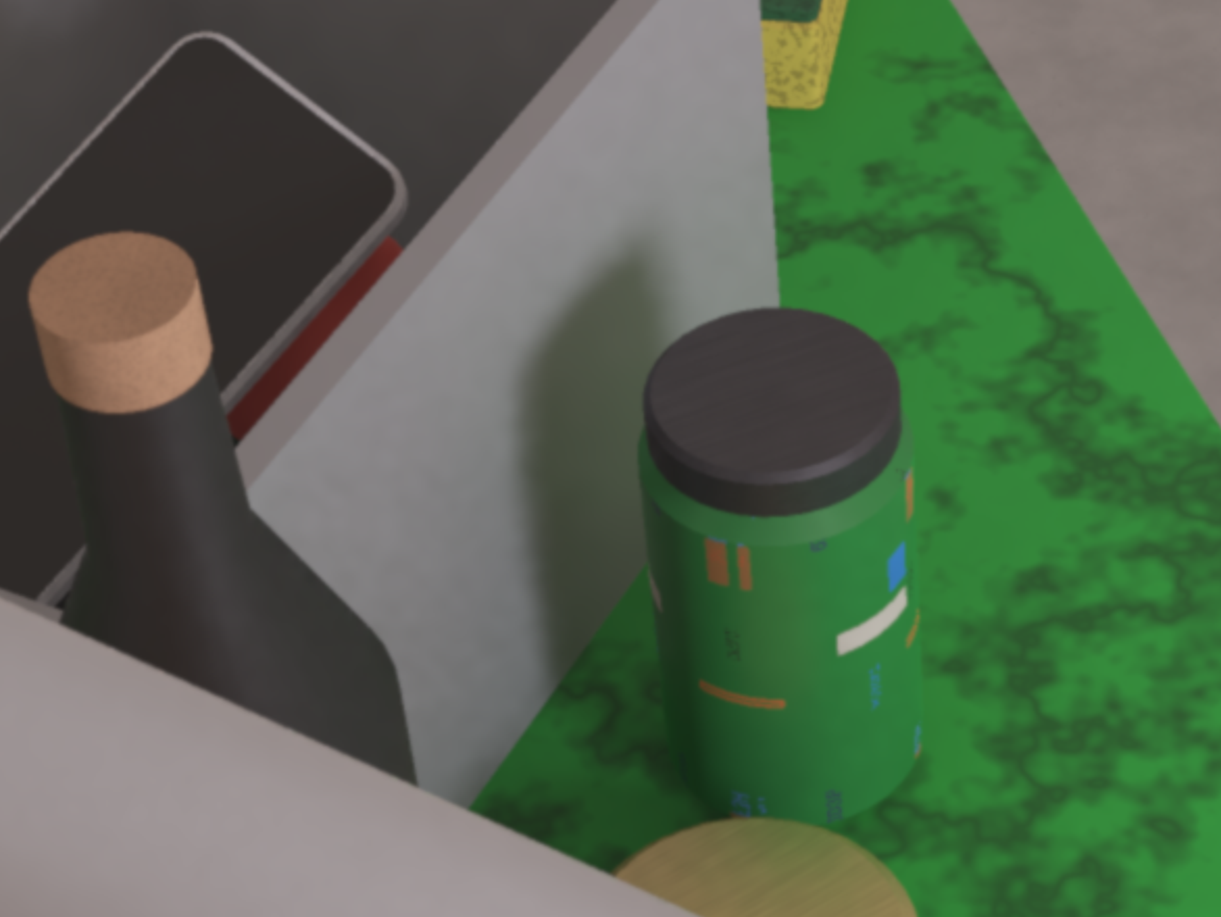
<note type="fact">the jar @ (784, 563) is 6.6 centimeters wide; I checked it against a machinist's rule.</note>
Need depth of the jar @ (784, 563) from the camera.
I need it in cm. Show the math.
Physical span ≈ 6.6 cm, as given
Opposite edges: (648, 570), (914, 561)
Span in pixels = sqrt((914 - 648)^2 + (570 - 561)^2) = 266 px
Focal length ≈ 3850 px
Depth = focal length * physical span / span in pixels = 3850 * 6.6 / 266 = 95.5 cm
